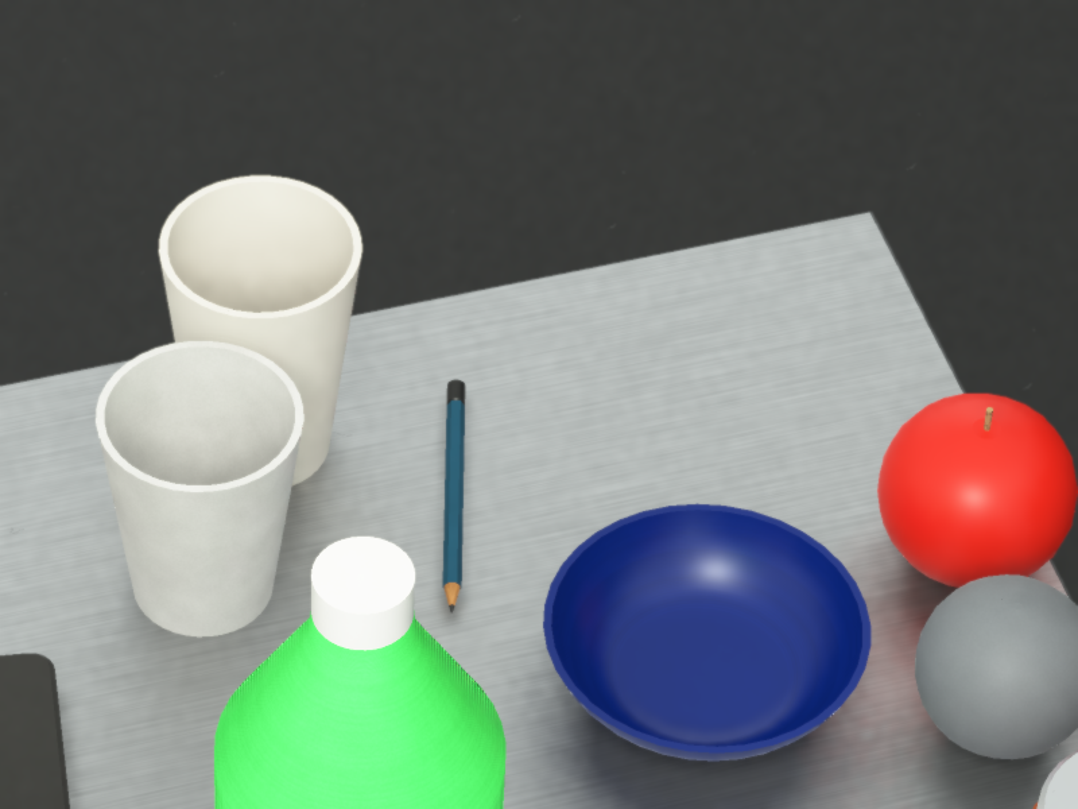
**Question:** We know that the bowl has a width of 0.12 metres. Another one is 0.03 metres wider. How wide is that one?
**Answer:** 0.15 metres

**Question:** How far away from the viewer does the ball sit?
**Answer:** 1.76 metres

